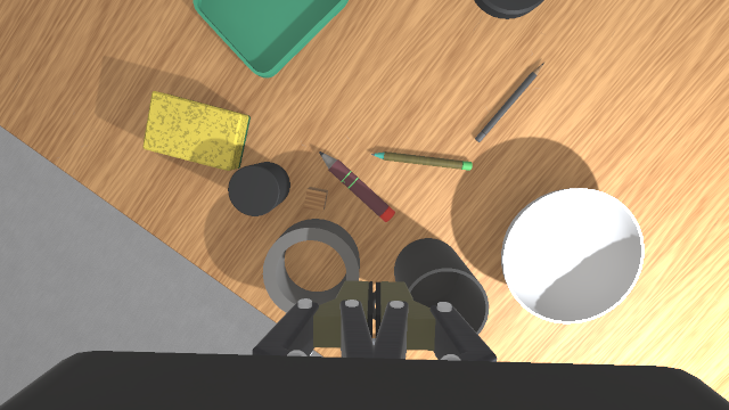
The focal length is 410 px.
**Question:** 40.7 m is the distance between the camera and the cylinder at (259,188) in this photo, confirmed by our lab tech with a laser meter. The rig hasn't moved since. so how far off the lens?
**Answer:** It looks closer to 40.7cm, so I'd double-check that 40.7 m.

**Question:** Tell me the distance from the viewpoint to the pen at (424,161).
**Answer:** 45.4cm.

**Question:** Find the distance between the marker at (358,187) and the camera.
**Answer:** Around 45.2cm.

